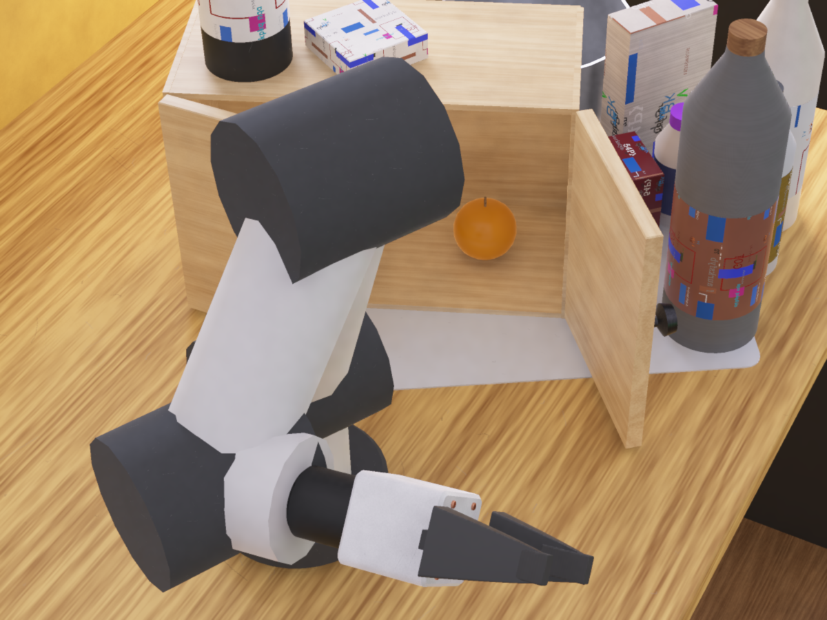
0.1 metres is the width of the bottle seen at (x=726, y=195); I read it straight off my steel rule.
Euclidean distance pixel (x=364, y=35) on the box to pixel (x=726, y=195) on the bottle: 0.38 metres
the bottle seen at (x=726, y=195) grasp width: 0.1 metres
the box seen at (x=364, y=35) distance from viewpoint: 1.63 metres
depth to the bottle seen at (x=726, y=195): 1.58 metres
